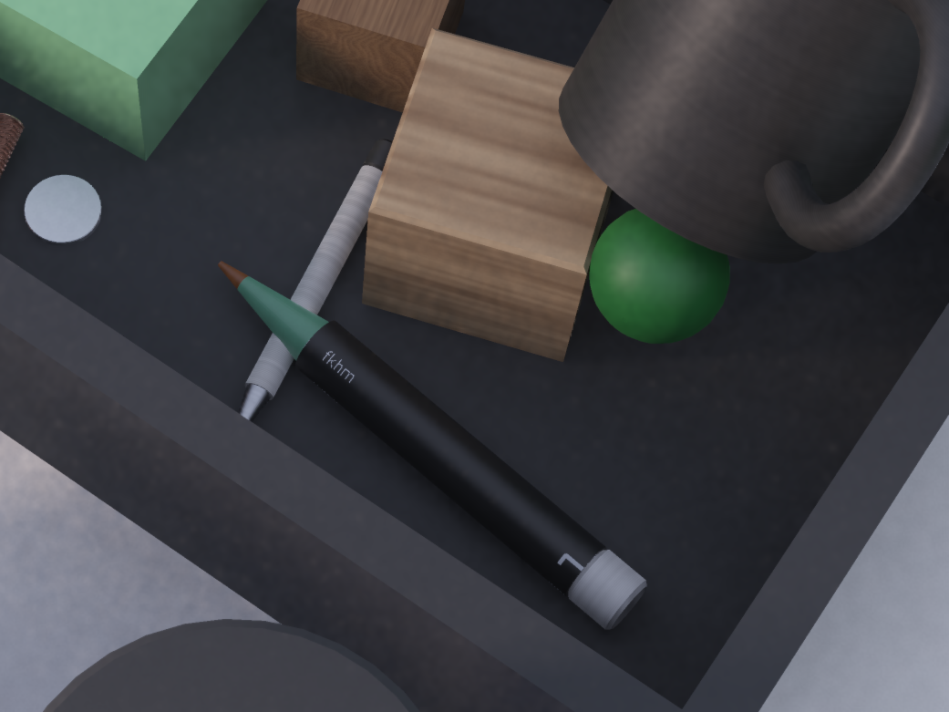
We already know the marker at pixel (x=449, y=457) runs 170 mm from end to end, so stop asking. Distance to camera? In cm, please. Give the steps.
True span = 17.0 cm (as stated)
Edges: (220, 261), (631, 609)
Span in pixels = sqrt((631 - 220)**2 + (609 - 261)**2) = 539 px
Focal length ~ 2380 px
Distance = focal length * true span / span in pixels = 2380 * 17.0 / 539 = 75.1 cm
